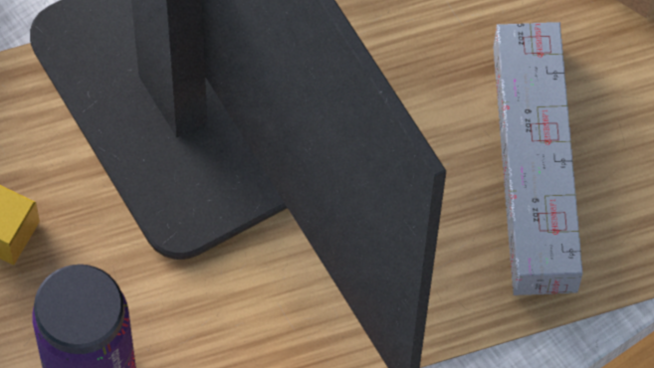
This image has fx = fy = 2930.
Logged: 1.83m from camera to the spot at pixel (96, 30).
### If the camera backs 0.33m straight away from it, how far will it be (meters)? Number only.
2.16

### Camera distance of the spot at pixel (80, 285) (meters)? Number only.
1.63

